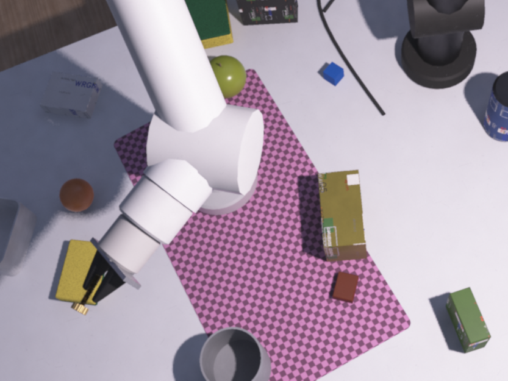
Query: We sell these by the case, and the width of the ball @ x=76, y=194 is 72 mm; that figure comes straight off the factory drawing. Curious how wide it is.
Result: 72 mm.
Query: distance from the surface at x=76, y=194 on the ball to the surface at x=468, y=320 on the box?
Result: 838 mm.
